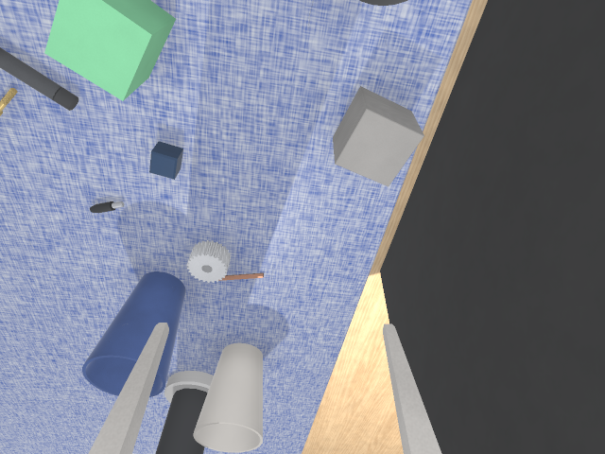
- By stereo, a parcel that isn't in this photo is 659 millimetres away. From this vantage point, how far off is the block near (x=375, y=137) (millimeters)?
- 271 millimetres
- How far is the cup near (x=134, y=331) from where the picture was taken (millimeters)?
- 358 millimetres
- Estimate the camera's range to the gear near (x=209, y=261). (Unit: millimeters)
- 388 millimetres
